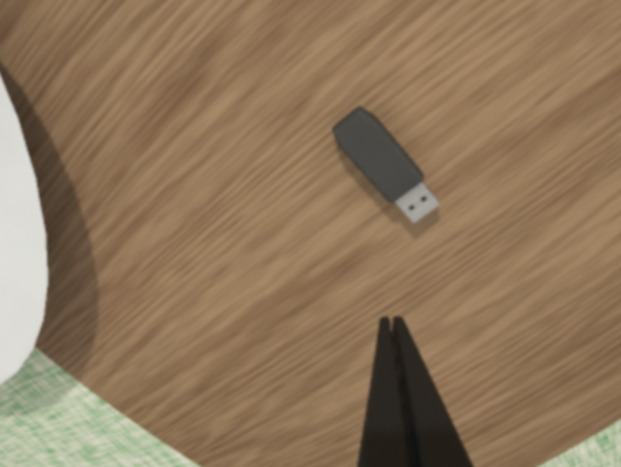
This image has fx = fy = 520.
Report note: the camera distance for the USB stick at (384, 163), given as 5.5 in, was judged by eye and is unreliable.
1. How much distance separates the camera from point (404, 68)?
Approximately 6.4 in.
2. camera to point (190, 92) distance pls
Approximately 6.7 in.
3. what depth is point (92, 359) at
Approximately 9.3 in.
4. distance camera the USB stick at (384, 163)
Approximately 6.8 in.
